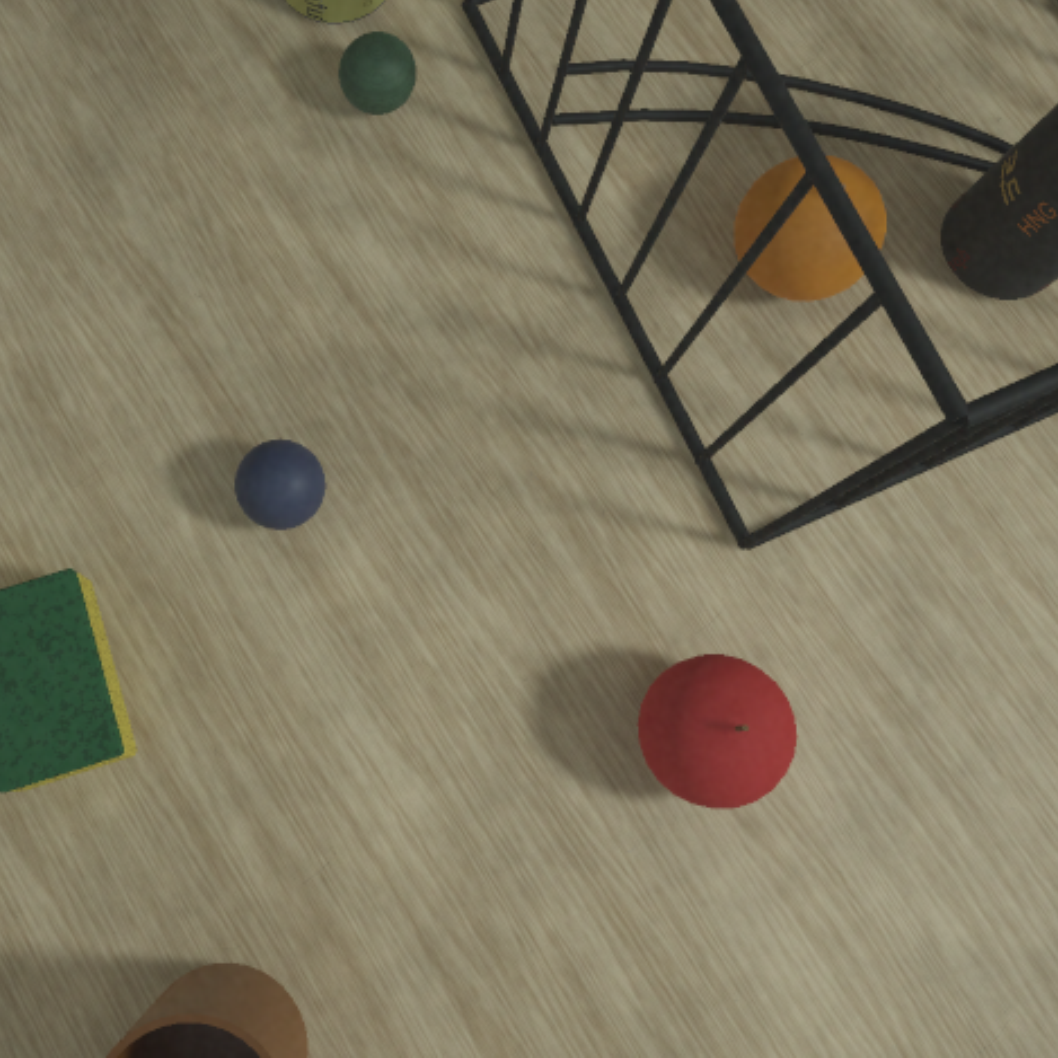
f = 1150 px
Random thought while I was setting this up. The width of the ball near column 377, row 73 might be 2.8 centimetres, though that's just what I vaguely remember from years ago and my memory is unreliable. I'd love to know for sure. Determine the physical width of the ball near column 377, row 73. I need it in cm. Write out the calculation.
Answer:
Depth ≈ 57.4 cm
Endpoints: (339, 73), (416, 73)
Size in the image = 416 − 339 = 77 px
Physical size = depth × size in the image ÷ focal length = 57.4 × 77 ÷ 1150 = 3.8 cm
